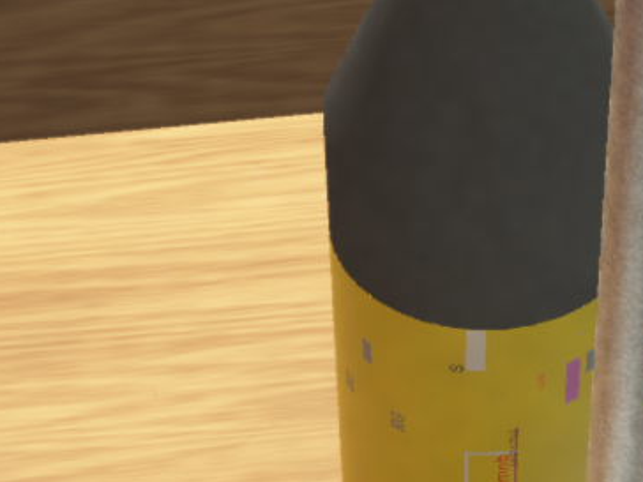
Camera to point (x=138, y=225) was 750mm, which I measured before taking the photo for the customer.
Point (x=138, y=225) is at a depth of 750mm.
